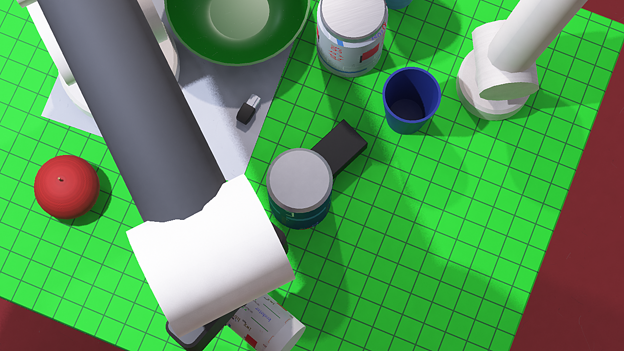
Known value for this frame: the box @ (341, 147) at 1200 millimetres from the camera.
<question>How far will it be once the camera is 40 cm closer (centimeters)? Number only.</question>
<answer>80</answer>
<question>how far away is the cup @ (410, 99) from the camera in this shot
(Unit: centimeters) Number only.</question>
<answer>123.1</answer>
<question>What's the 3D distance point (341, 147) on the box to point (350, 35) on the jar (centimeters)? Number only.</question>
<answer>13</answer>
